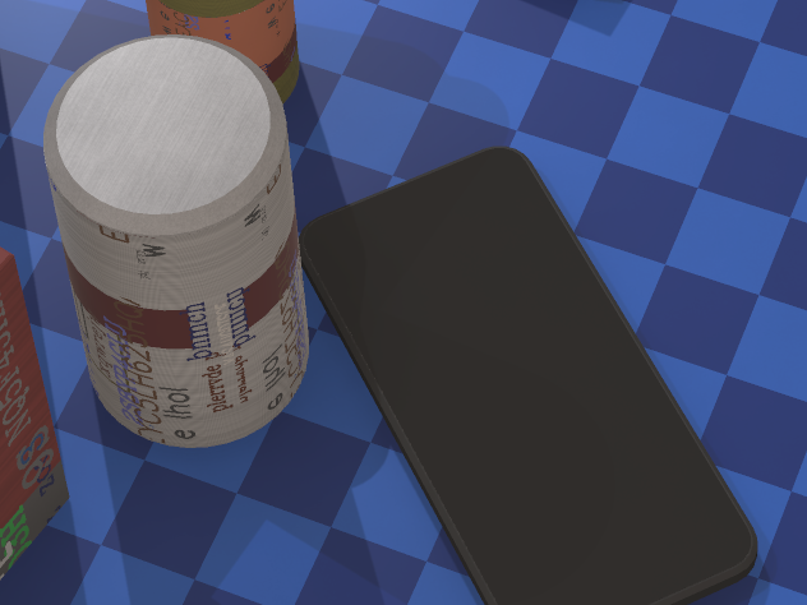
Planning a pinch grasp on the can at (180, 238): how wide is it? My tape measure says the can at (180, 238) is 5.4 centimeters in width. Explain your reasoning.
Actual size ≈ 5.4 cm (given)
So the width is 5.4 cm.
